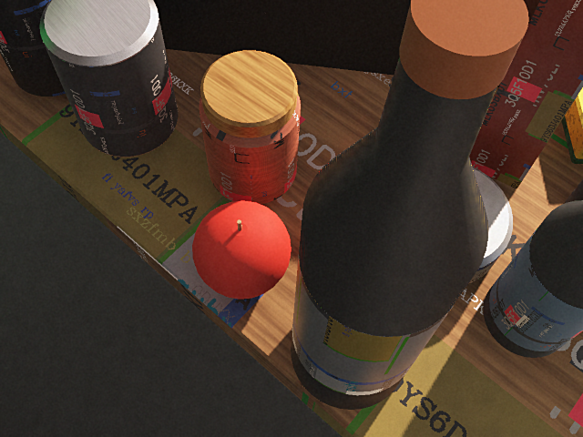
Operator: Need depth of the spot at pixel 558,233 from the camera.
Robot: ~34.6 cm
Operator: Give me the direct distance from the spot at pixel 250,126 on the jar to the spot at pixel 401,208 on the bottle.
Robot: ~19 cm
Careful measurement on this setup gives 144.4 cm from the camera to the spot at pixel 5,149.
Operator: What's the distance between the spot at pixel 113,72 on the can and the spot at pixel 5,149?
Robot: ~115 cm
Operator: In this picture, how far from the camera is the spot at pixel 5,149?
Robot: 144.4 cm
